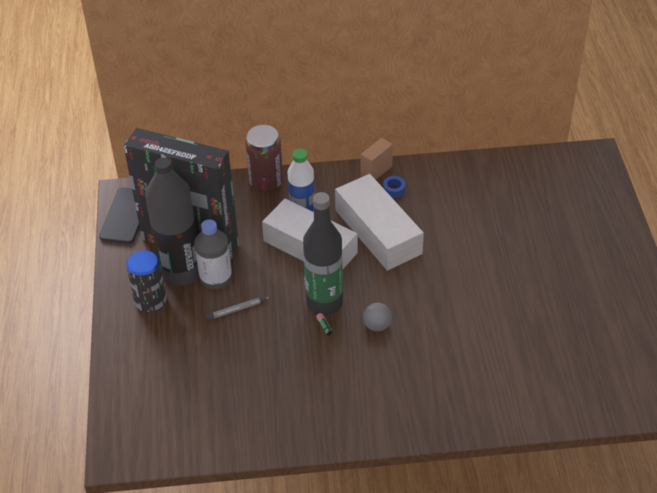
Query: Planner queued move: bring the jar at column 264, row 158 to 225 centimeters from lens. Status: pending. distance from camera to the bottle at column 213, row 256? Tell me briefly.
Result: About 238 centimeters.
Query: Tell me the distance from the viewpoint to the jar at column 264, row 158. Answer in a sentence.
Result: I'd say 256 centimeters.
